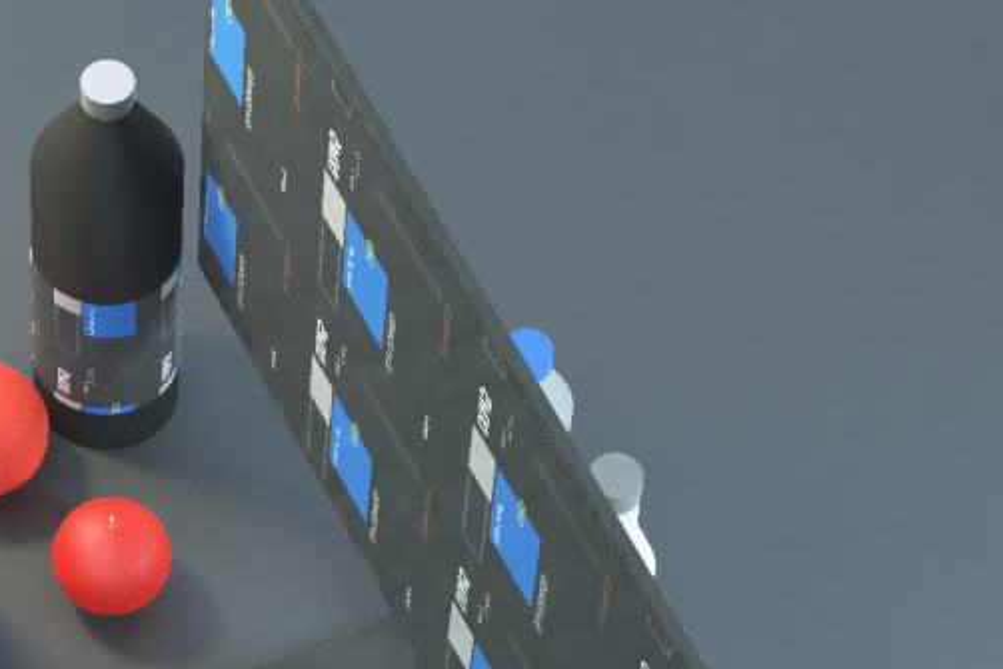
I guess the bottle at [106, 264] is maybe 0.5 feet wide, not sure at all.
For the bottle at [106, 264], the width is 0.3 feet.
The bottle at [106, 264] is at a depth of 9.4 feet.
